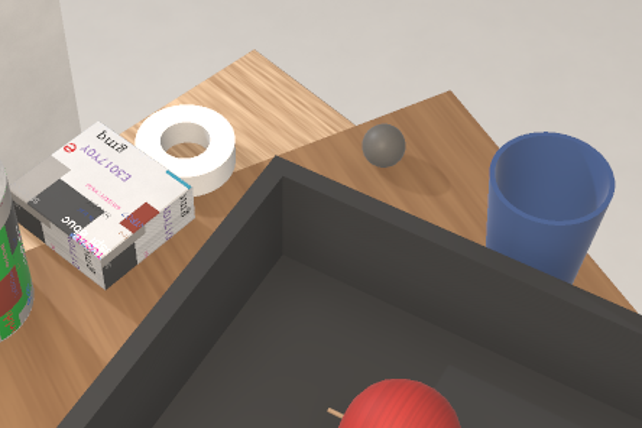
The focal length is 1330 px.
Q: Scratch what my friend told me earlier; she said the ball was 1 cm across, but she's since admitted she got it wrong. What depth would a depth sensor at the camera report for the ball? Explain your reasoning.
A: Physical size ≈ 2.8 cm
Edge pixels: (362, 146), (405, 146)
Size in pixels = 405 - 362 = 43 px
Distance = focal length · physical size / size in pixels = 1330 · 2.8 / 43 = 86.6 cm
